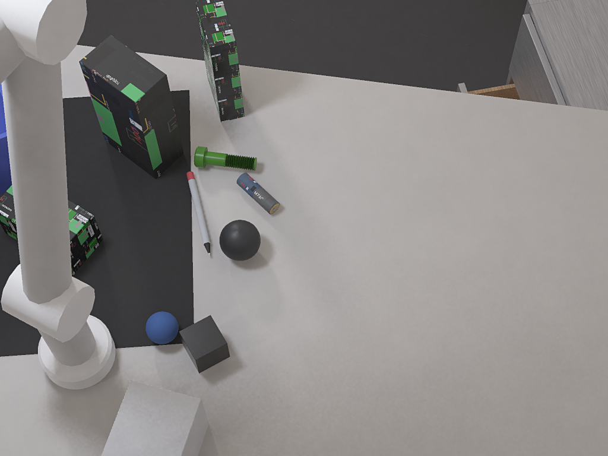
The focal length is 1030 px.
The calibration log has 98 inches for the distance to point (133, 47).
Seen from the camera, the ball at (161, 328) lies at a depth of 48 inches.
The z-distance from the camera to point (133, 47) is 98 inches.
